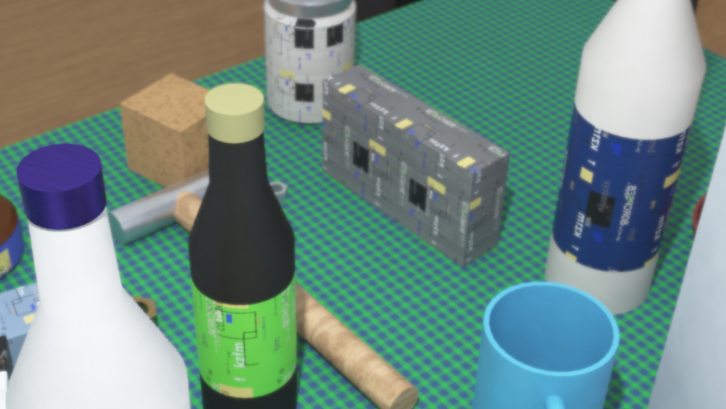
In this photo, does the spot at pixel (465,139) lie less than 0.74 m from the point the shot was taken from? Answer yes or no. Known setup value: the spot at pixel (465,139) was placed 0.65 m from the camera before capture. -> yes
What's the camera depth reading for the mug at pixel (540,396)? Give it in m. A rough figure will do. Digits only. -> 0.49
